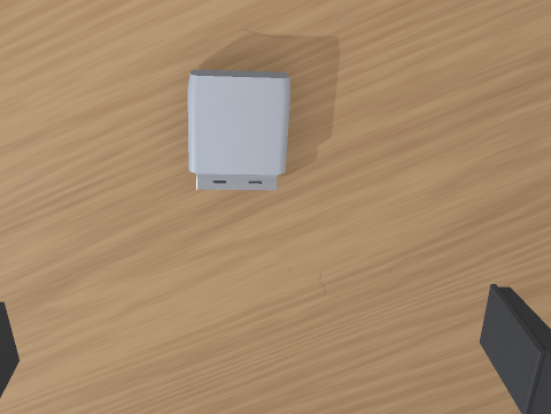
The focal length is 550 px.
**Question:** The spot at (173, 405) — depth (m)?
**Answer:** 0.28 meters

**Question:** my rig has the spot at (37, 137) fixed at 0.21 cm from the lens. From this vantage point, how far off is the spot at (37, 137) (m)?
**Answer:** That 0.21 cm doesn't fit this picture. I'd estimate 0.21 meters.

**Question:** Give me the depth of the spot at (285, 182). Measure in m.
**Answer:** 0.23 meters

